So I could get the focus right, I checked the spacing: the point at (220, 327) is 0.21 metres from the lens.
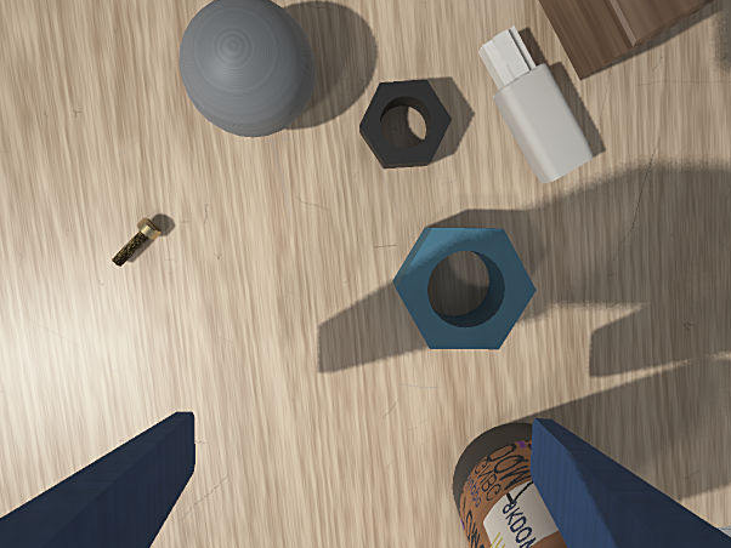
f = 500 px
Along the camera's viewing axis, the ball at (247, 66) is 0.16 metres out.
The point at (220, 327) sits 0.21 metres from the camera.
